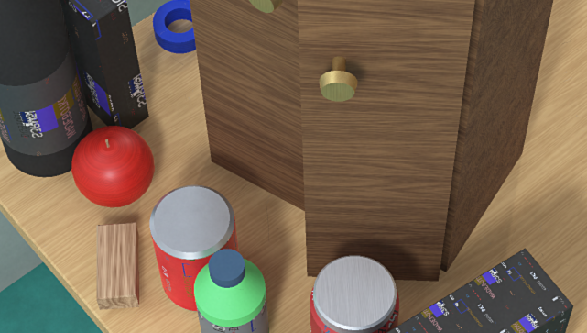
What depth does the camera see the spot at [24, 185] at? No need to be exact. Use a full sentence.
Measured from the camera, the spot at [24, 185] is 142 centimetres away.
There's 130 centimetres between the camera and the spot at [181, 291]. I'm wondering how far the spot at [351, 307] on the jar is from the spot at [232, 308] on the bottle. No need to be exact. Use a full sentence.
Between the spot at [232, 308] on the bottle and the spot at [351, 307] on the jar, the distance is 10 centimetres.
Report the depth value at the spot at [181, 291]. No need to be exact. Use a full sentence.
The depth of the spot at [181, 291] is 130 centimetres.
